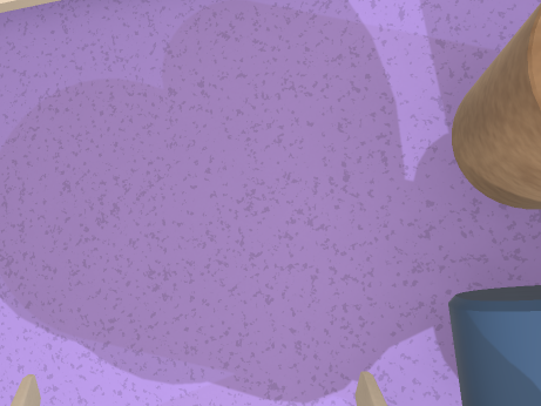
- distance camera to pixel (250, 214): 146 millimeters.
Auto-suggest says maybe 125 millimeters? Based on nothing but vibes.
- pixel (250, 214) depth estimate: 146 millimeters.
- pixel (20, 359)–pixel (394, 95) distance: 129 millimeters.
